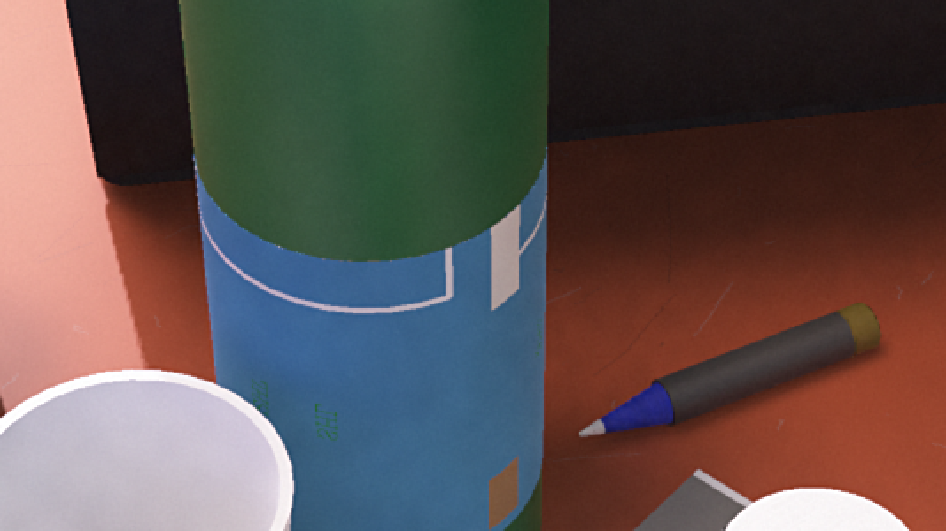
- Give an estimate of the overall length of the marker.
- 0.1 metres.
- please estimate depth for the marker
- 0.817 metres.
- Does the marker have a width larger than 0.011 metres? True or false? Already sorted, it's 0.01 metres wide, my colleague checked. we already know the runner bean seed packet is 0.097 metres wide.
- False.
